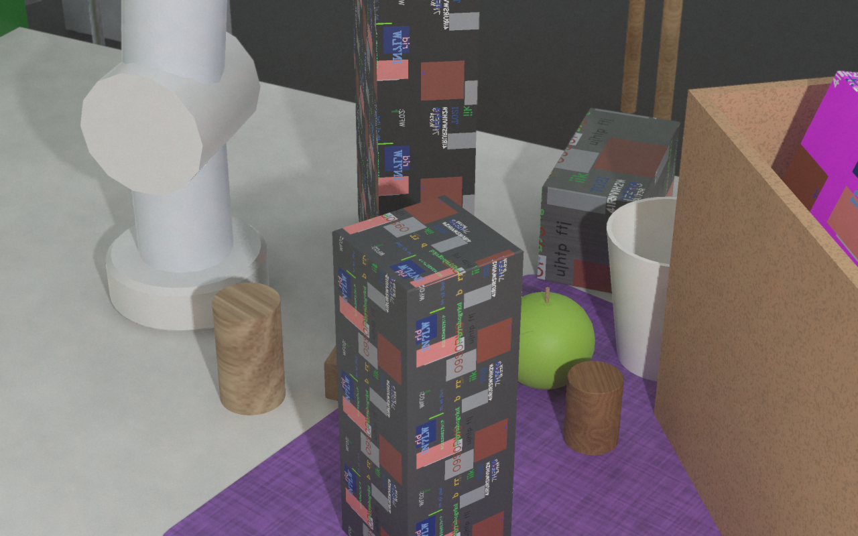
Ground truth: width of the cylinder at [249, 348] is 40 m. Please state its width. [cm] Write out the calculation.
40 m can't be right, so I'll go by the picture.
Distance ≈ 90.4 cm
Endpoints: (215, 351), (282, 346)
Size in the image = √((282 - 215)² + (351 - 346)²) = 67 px
Focal length ≈ 1490 px
True size = distance × size in the image / focal length = 90.4 × 67 / 1490 = 4.1 cm
